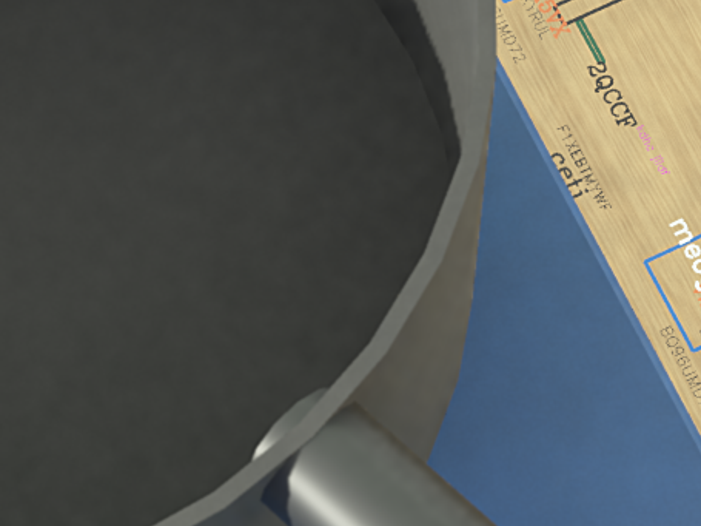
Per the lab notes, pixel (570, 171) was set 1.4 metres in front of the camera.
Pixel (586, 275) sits 0.66 metres from the camera.
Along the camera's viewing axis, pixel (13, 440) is 0.647 metres out.
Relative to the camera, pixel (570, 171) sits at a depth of 1.4 metres.
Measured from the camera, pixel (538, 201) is 0.666 metres away.
